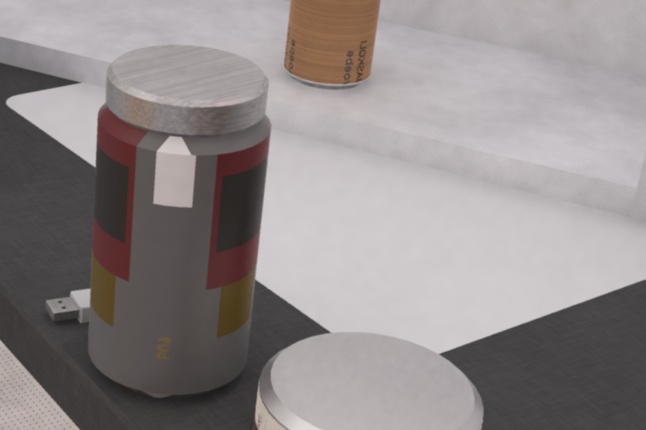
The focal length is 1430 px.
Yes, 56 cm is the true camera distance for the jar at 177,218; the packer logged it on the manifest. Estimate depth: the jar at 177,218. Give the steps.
Depth = 56.0 cm (from the question)
No estimate is needed, so the answer is 56.0 cm.
